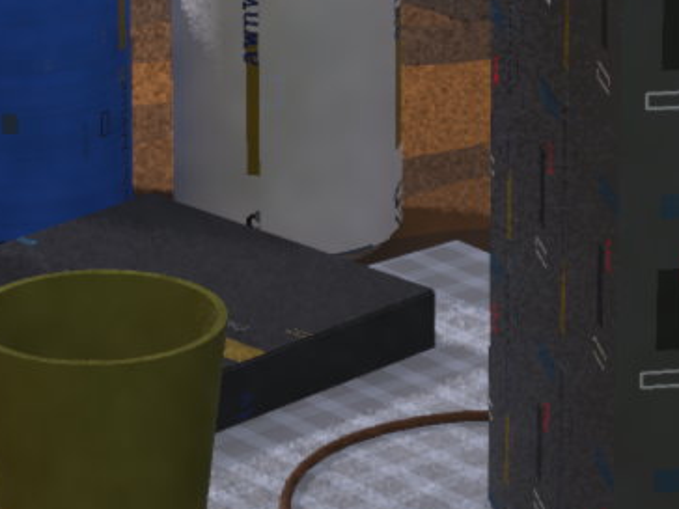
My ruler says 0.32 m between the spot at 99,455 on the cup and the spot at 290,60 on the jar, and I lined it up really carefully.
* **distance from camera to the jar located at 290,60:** 1.66 m
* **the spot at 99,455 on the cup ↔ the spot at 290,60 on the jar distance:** 0.32 m
